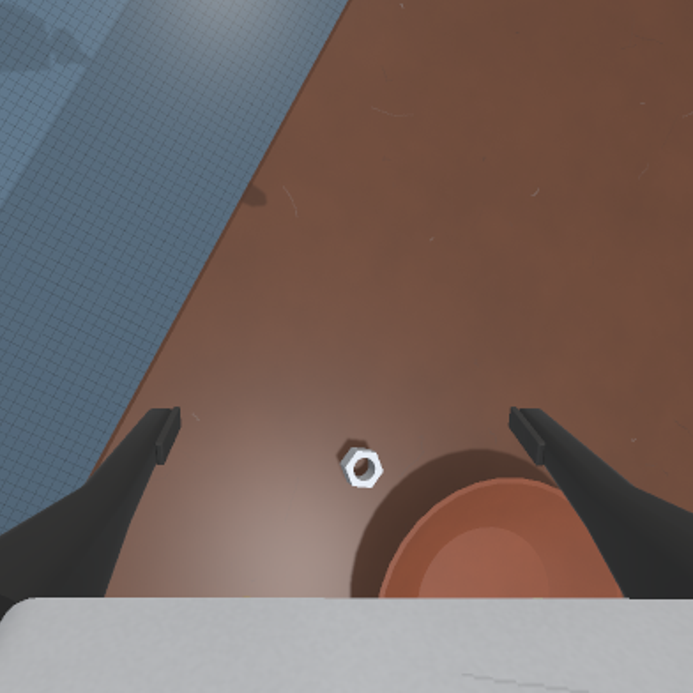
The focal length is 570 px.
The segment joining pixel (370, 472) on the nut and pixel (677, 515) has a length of 23.1 centimetres.
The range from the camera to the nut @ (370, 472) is 32.8 centimetres.
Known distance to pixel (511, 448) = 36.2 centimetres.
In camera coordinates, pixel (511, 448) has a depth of 36.2 centimetres.
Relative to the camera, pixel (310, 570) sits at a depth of 32.4 centimetres.
